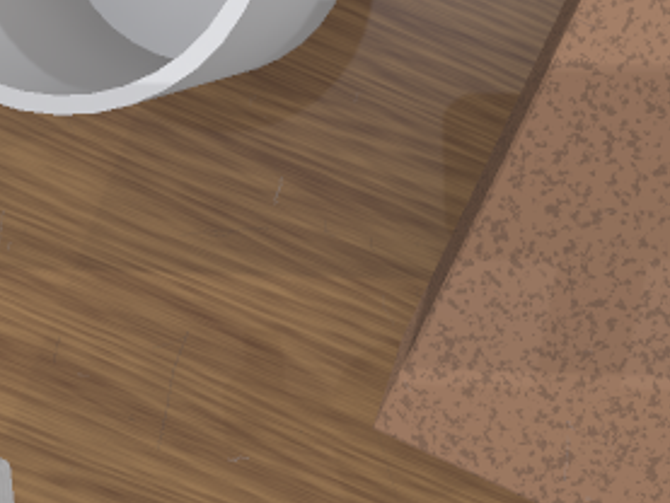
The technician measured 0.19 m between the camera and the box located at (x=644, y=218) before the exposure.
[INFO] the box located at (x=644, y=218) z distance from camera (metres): 0.19
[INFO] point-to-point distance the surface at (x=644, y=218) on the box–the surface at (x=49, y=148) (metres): 0.143
